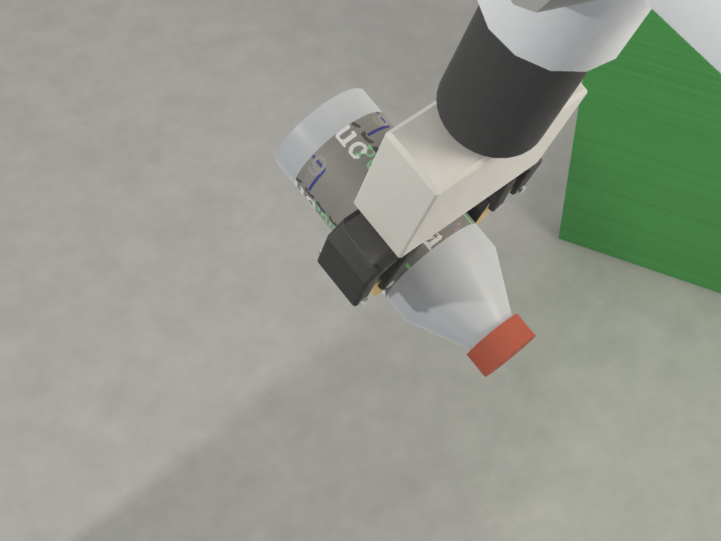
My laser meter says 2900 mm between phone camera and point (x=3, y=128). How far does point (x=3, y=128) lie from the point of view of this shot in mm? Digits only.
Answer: 2900
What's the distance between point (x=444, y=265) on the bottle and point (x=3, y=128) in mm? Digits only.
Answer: 2338
